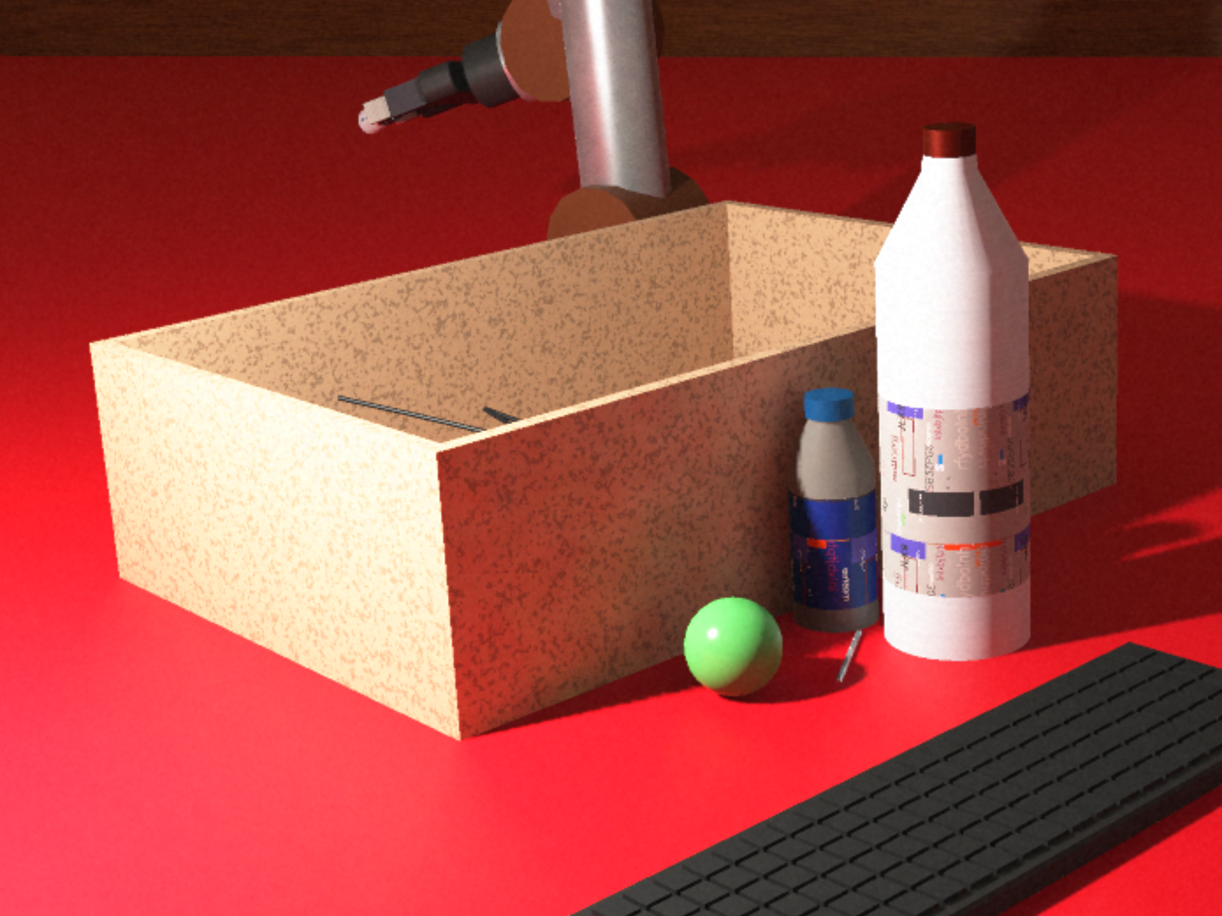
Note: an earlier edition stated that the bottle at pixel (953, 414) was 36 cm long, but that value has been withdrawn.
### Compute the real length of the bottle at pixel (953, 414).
It's 31.5 cm long.

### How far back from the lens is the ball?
I'd say 120.6 cm.

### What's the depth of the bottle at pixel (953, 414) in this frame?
Around 122.4 cm.

